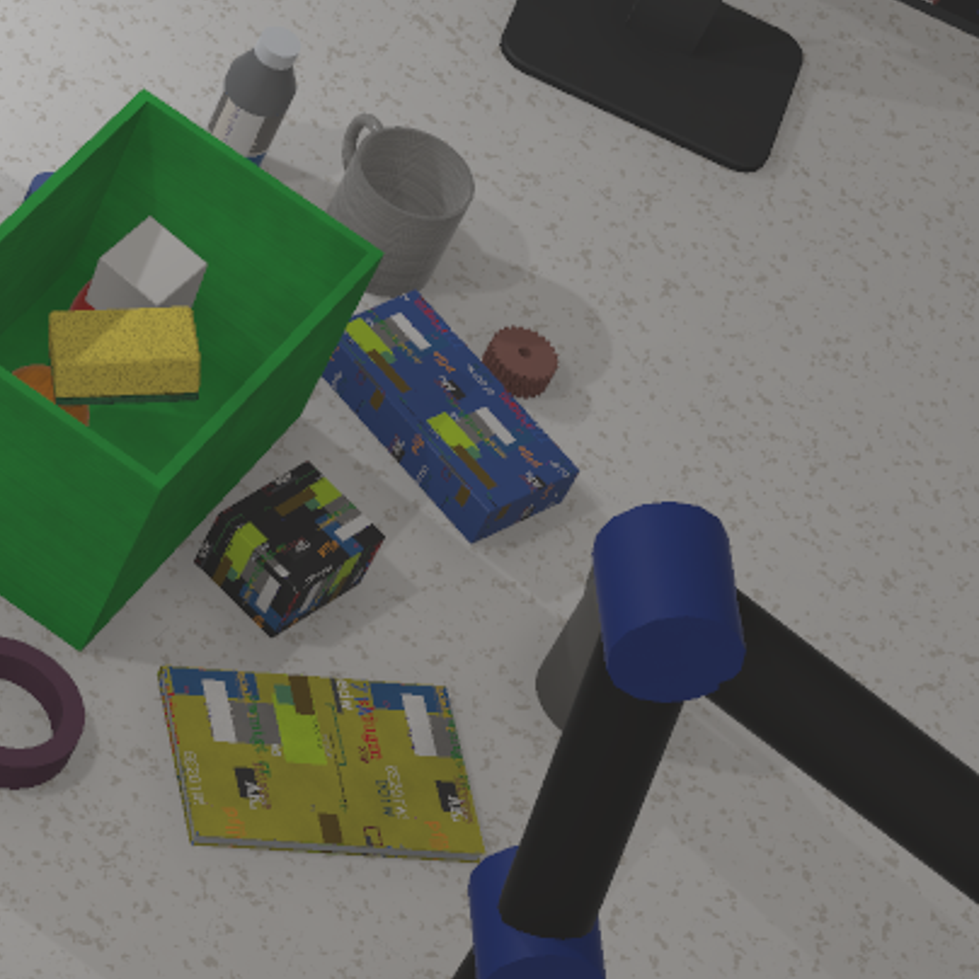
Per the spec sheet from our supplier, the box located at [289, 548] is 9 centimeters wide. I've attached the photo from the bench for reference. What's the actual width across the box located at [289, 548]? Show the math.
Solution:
True size ≈ 9.0 cm (from the question)
There's nothing to calculate: the width is 9.0 cm.
